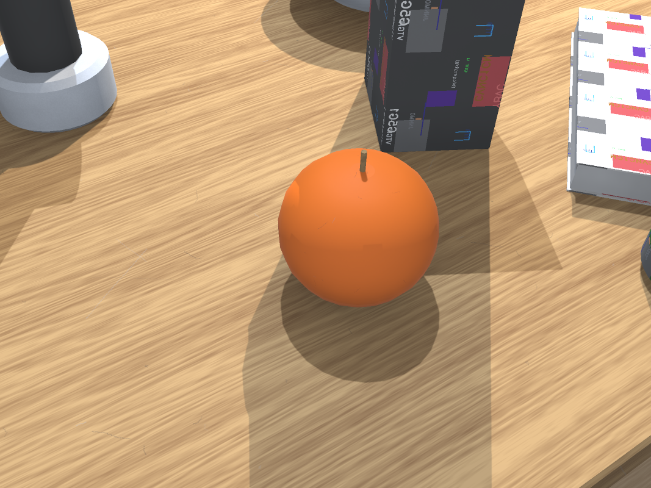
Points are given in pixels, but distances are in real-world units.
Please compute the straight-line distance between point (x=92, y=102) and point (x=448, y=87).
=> 21.2 centimetres.
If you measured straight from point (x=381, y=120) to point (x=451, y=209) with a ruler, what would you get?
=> 7 centimetres.
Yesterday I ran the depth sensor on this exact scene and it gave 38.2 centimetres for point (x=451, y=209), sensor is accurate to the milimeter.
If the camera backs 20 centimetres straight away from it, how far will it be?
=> 58.2 centimetres.
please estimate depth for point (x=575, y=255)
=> 36 centimetres.
